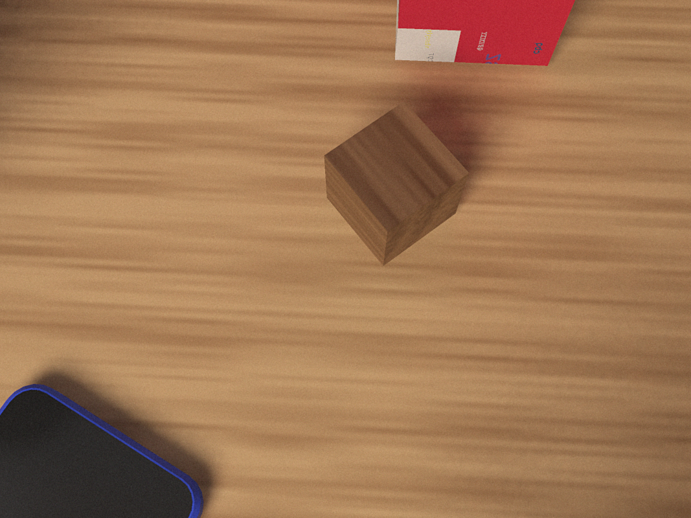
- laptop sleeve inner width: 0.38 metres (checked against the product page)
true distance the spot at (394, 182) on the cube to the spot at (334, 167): 0.02 metres
